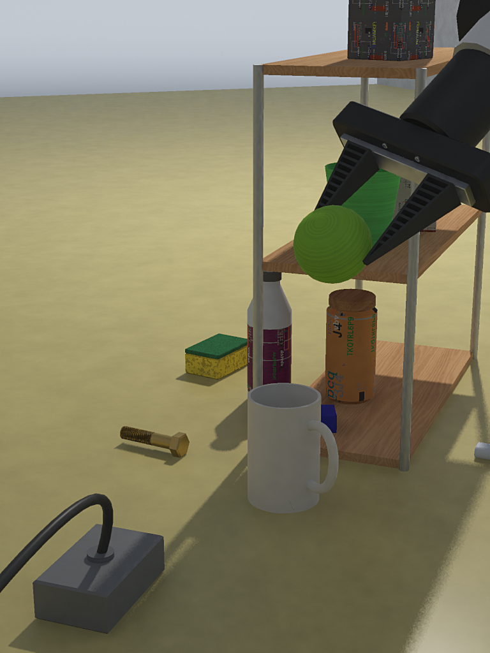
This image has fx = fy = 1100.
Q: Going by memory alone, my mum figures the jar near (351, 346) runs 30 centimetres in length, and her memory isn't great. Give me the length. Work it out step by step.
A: Depth ≈ 138.3 cm
Endpoints: (350, 404), (352, 289)
Apparent size = √((352 - 350)² + (404 - 289)²) = 115 px
Physical size = depth · apparent size / focal length = 138.3 · 115 / 1100 = 14.5 cm
